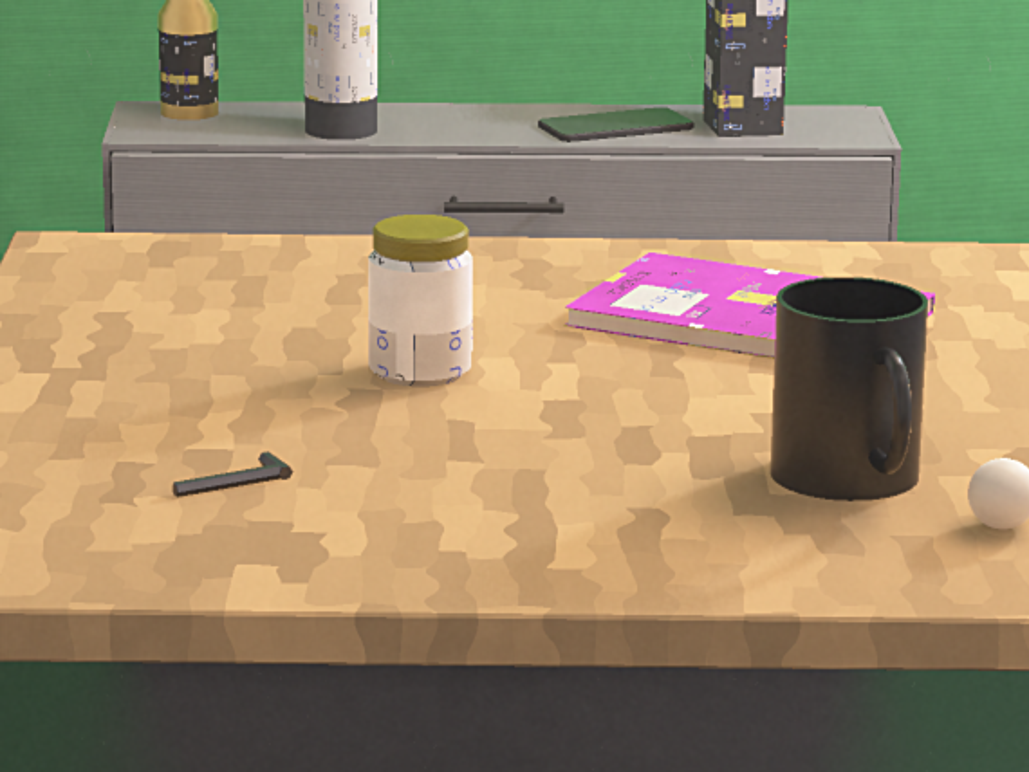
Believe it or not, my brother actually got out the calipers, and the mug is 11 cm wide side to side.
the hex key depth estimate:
260 cm
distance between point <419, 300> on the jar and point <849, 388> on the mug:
40 cm
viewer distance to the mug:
257 cm
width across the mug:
11 cm
